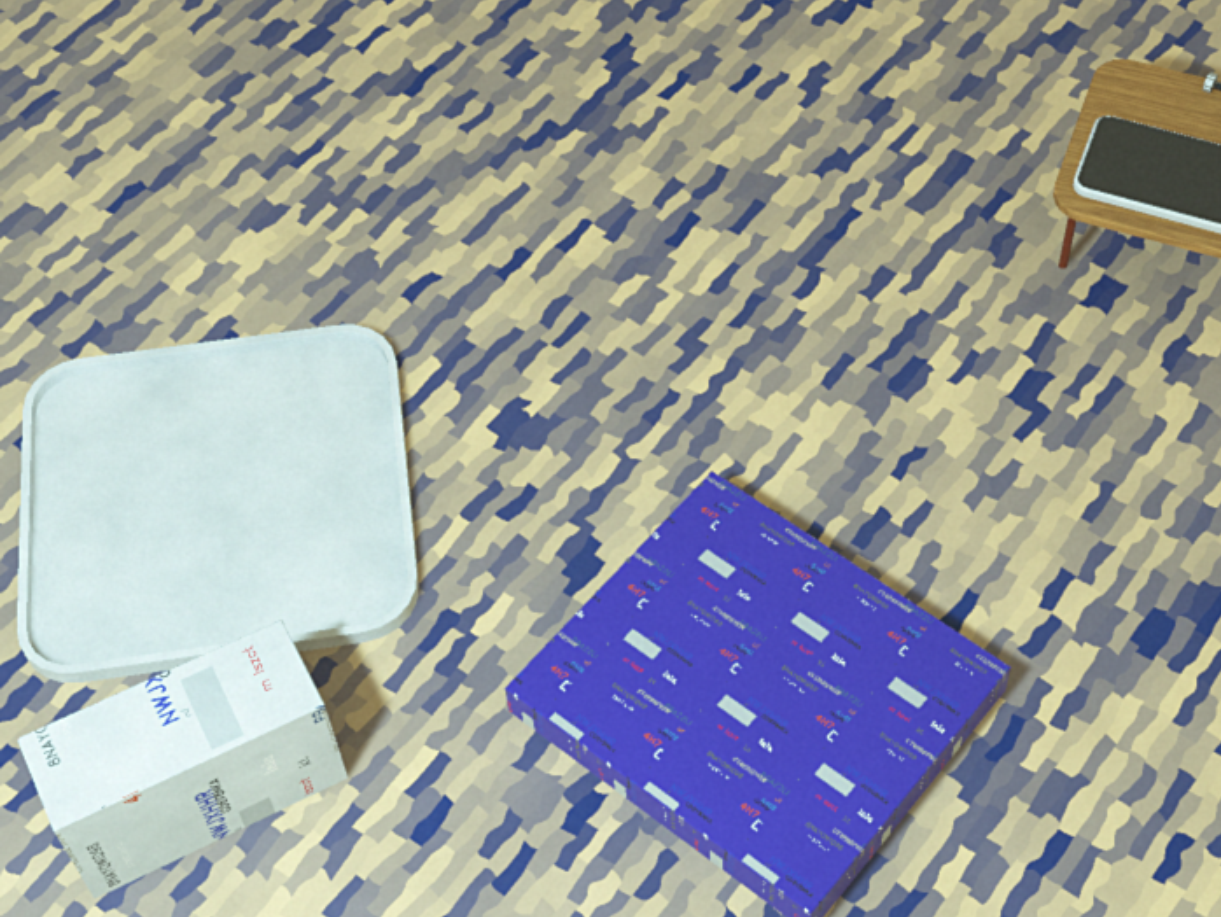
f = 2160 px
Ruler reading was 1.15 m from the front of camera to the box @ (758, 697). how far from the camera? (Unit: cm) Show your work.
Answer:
Distance = 115.0 cm (as stated)
So the depth is 115.0 cm.
